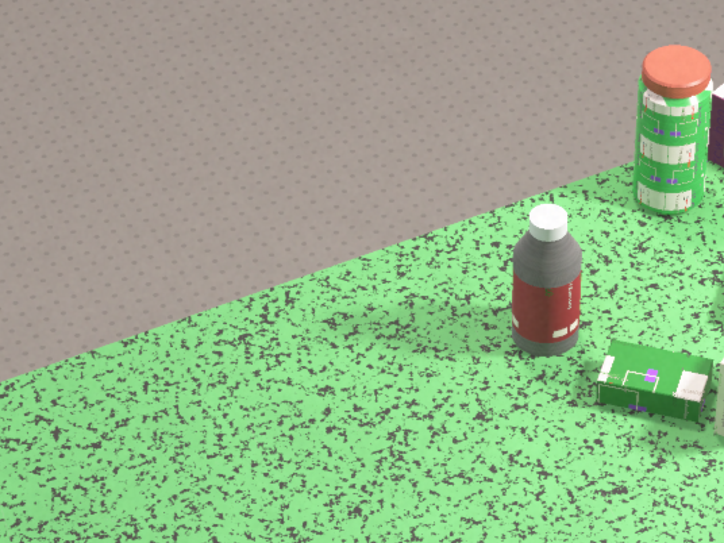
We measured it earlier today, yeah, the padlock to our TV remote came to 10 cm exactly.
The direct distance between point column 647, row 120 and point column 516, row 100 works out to 139 cm.
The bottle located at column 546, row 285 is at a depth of 211 cm.
